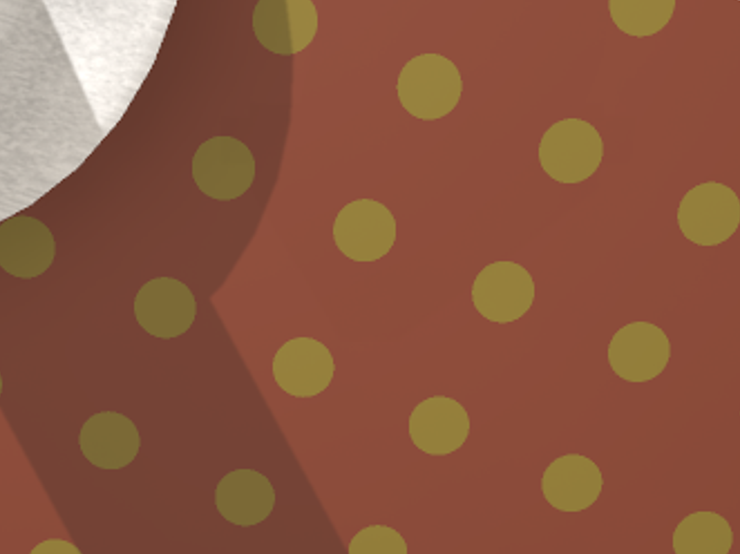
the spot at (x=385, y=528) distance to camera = 11.1 in
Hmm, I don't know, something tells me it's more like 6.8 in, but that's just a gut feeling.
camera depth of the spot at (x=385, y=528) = 11.1 in
